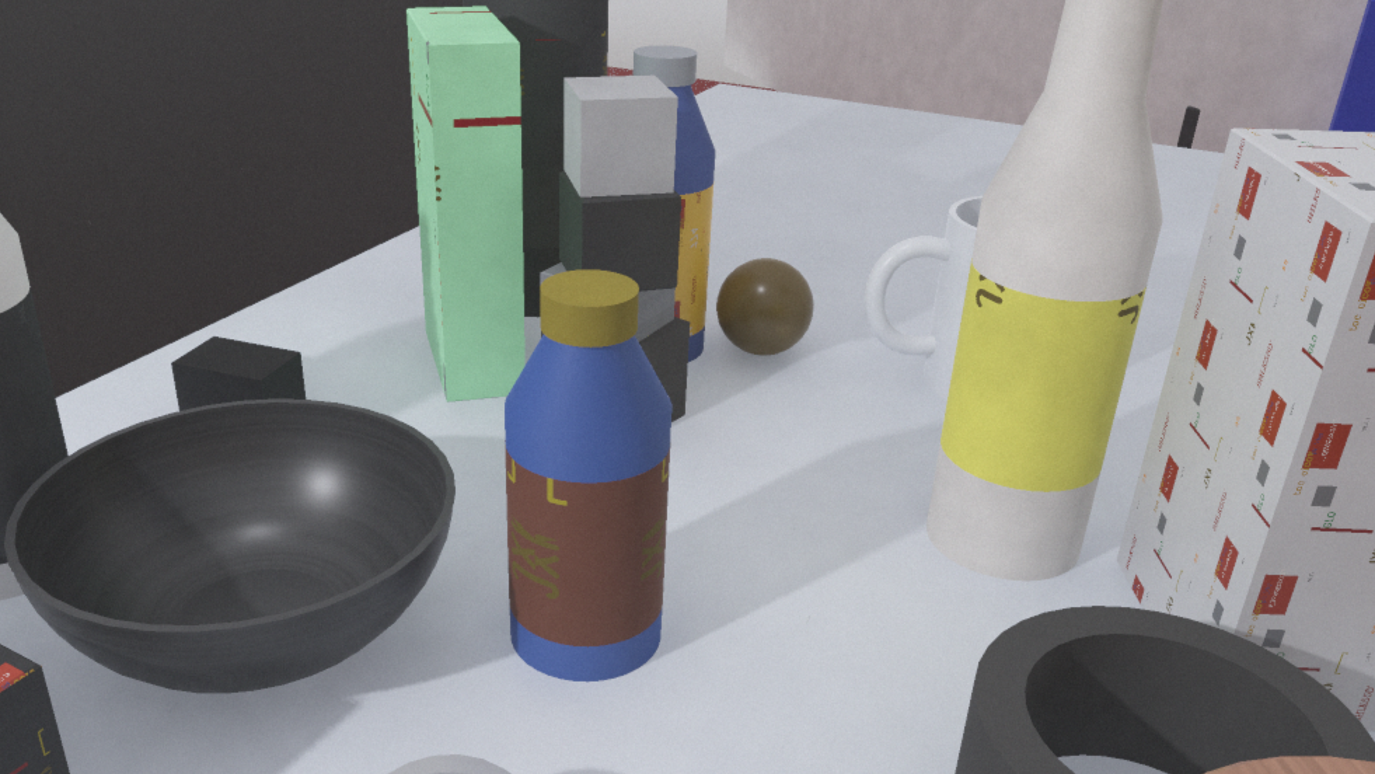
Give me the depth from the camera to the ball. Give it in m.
0.604
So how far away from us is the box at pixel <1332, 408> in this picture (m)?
0.338
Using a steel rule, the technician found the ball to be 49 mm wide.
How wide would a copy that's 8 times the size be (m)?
0.392
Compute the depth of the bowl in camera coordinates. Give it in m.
0.465
